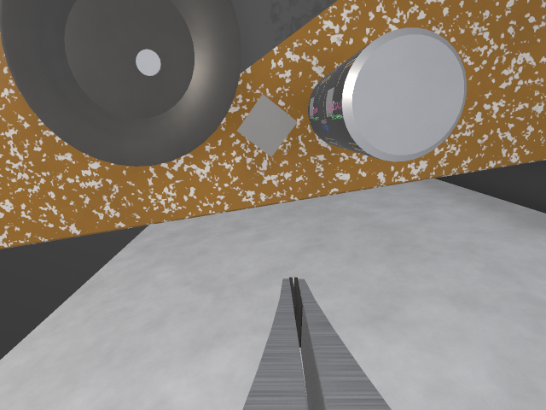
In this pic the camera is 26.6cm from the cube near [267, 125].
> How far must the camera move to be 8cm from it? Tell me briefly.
That comes to 18.6cm.
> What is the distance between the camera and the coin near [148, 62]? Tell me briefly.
27.7cm from the camera.
